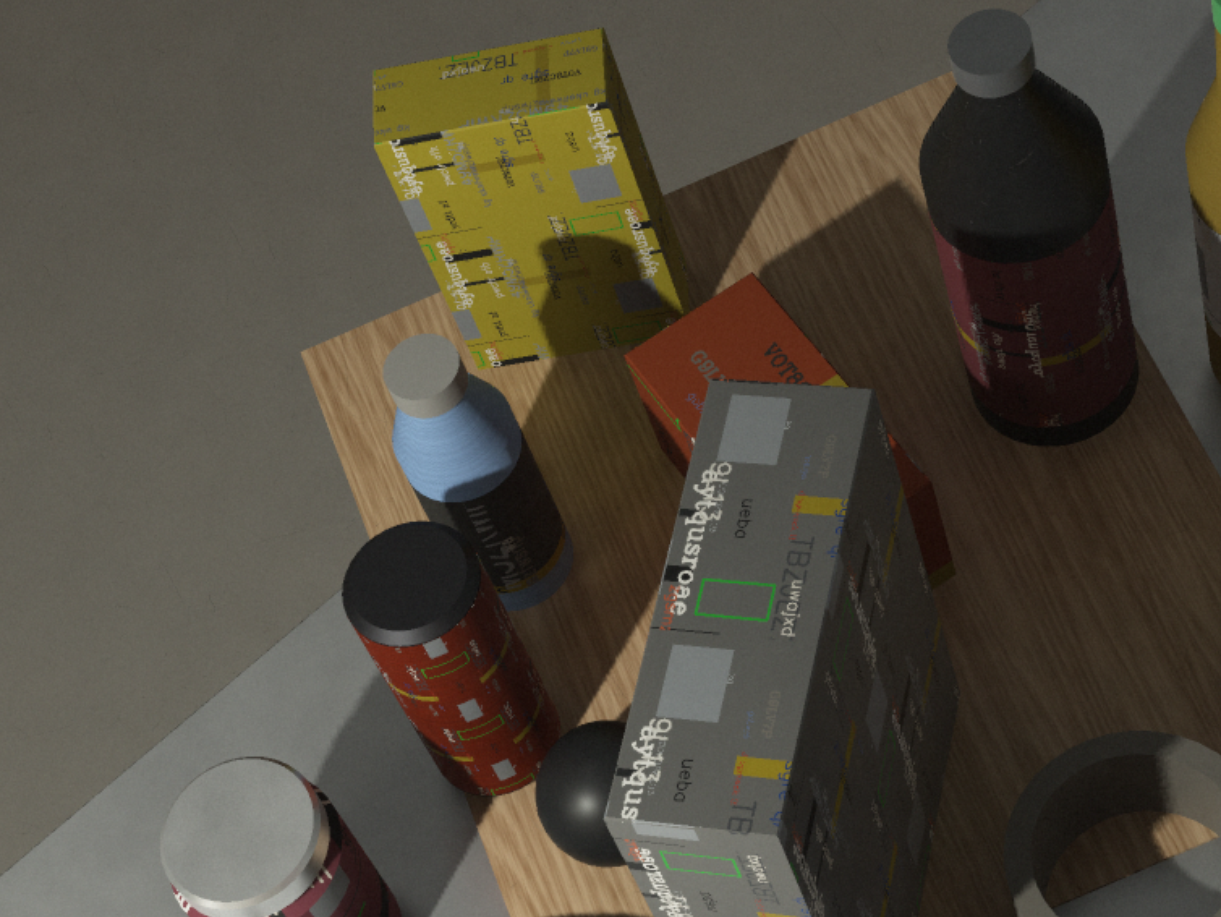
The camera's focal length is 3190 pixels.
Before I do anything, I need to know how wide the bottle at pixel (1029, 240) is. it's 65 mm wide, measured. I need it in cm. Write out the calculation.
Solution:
Physical size = 6.5 cm (as stated)
There's nothing to calculate: the width is 6.5 cm.
